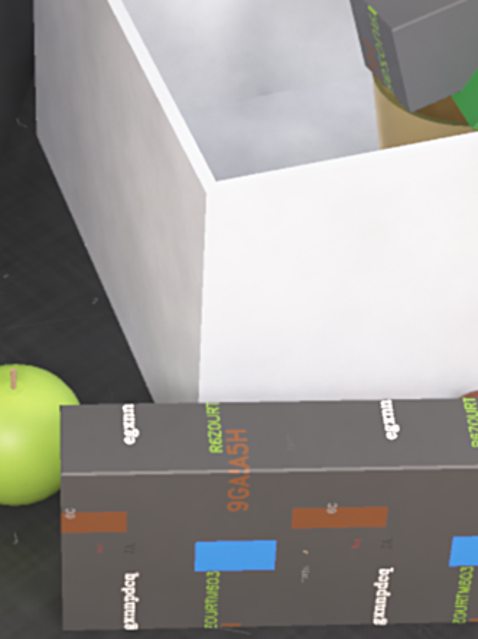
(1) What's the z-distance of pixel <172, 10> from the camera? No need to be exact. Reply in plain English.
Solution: It's about 116 cm away.
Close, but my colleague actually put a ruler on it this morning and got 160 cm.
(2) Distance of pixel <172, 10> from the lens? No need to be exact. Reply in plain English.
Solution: That's 160 cm.
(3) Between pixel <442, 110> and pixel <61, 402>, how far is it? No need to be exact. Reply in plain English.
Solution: It comes to 39 cm.
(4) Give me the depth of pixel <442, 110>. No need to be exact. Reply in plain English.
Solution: The depth is 160 cm.
